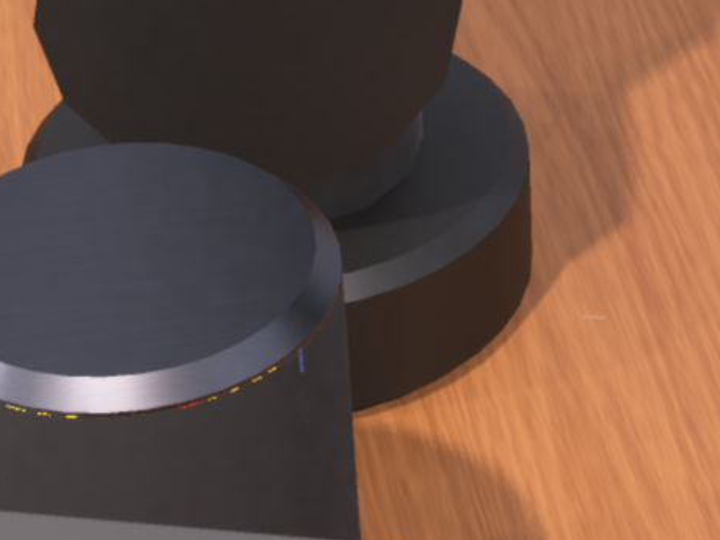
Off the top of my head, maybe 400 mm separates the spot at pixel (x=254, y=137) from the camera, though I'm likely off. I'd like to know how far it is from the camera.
About 718 mm
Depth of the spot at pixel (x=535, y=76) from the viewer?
About 851 mm
